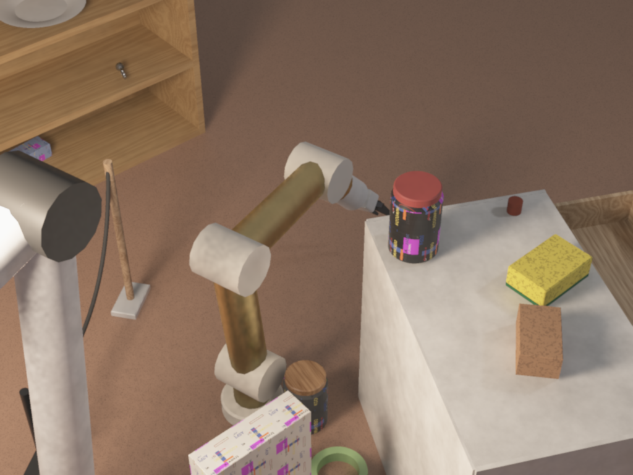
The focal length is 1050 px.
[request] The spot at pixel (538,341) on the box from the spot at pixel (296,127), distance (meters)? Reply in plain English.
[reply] I get 1.32 m.
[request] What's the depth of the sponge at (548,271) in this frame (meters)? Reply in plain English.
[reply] Looks like 1.58 m.
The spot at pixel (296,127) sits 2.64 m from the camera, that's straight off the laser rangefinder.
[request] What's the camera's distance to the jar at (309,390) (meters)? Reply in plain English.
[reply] The camera is 1.85 m from the jar at (309,390).
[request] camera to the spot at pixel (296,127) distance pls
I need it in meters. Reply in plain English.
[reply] The camera is 2.64 m from the spot at pixel (296,127).
